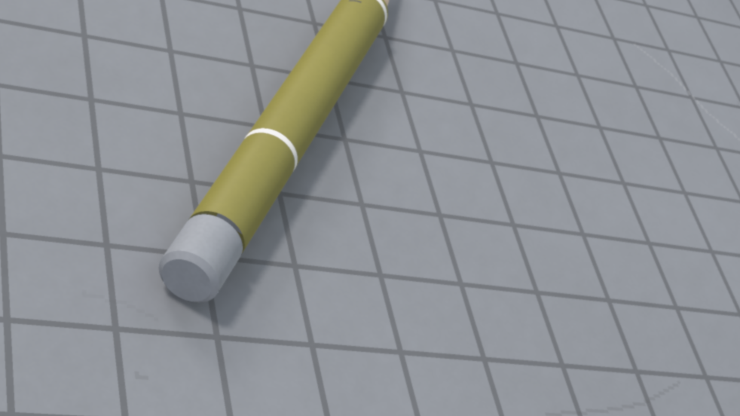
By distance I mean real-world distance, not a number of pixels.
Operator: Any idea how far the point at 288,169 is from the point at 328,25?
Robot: About 4.6 cm.
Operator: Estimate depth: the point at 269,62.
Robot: About 28.1 cm.
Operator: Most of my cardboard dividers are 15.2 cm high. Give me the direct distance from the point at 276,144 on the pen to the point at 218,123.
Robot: About 1.9 cm.
